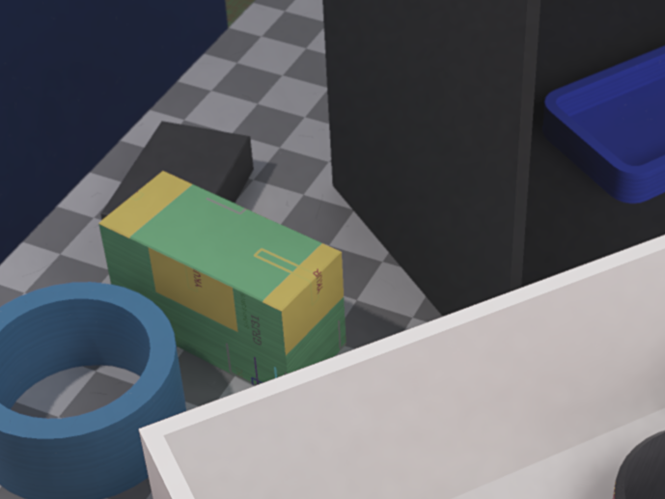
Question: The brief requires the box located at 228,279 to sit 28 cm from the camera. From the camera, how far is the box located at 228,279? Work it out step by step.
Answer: Physical size ≈ 13.4 cm
Opposite edges: (99, 228), (344, 340)
Size in the image = √((344 - 99)² + (340 - 228)²) = 269 px
Focal length ≈ 1430 px
Depth = focal length · physical size / size in the image = 1430 · 13.4 / 269 = 71.2 cm
